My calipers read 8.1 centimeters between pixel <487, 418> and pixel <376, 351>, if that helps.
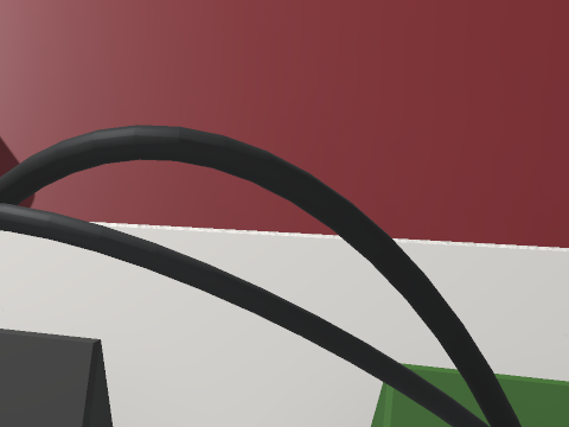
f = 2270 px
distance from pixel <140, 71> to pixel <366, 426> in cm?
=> 60.3 centimetres.
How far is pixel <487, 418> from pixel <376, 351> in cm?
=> 8.1 centimetres.
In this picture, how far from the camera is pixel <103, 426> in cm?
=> 52.8 centimetres.
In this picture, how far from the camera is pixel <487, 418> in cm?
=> 45.6 centimetres.
